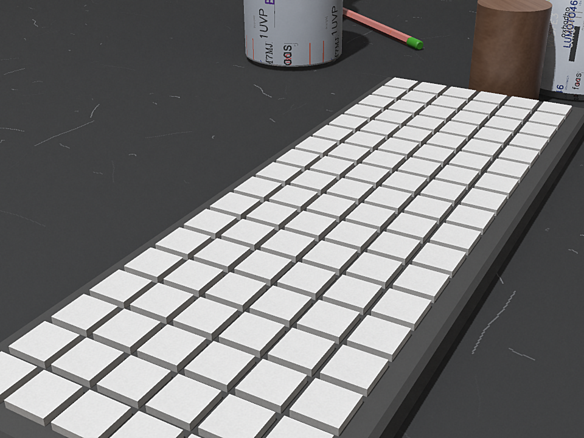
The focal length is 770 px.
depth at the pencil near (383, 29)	64.6 cm
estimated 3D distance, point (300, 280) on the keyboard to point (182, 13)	50.1 cm
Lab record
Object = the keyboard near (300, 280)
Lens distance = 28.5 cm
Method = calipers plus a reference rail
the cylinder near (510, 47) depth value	46.6 cm
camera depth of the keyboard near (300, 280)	28.5 cm
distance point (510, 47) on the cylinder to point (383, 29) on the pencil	19.6 cm
